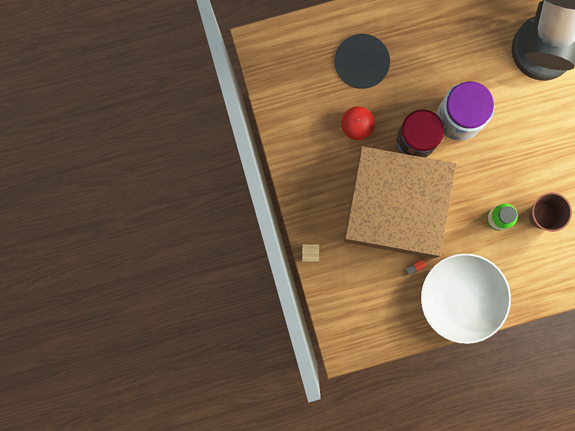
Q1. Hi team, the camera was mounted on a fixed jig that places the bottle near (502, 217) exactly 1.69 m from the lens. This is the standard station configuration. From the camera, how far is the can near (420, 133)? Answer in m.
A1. That's 1.69 m.

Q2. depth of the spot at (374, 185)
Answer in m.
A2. That's 1.69 m.

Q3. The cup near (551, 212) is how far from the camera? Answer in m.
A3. That's 1.77 m.

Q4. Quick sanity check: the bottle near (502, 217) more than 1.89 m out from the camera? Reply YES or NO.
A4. NO

